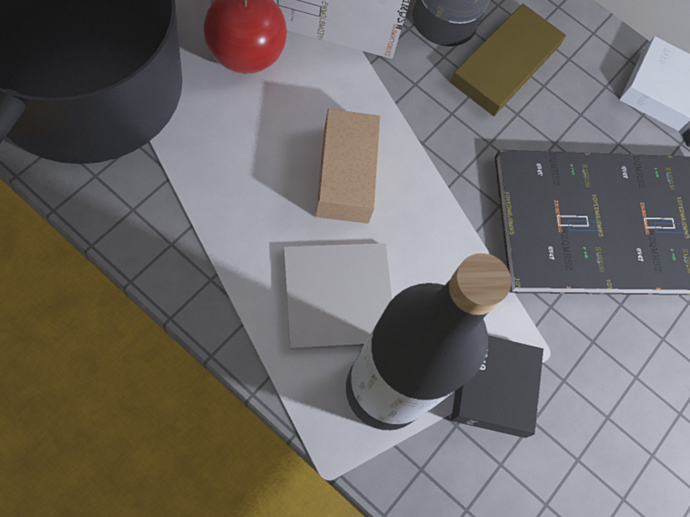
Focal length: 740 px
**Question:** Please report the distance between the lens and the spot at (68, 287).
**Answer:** 147.5 cm, roughly.

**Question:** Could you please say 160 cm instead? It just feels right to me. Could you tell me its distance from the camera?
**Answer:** It's 147.5 cm away.

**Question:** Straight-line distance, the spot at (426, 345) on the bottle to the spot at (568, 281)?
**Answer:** Around 30.8 cm.

